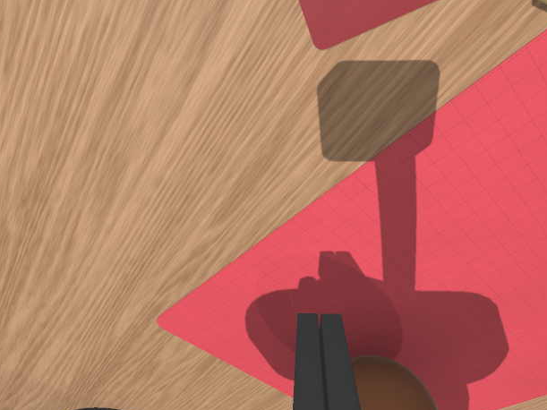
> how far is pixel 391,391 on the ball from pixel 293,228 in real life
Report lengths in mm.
It's about 99 millimetres.
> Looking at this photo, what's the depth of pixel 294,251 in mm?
Pixel 294,251 sits about 168 millimetres away.
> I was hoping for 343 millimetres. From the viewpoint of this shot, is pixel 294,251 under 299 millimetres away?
Yes
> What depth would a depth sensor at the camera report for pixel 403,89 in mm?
I'd estimate 122 millimetres.
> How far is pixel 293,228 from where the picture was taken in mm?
160 millimetres.
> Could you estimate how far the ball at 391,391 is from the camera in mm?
Looks like 177 millimetres.
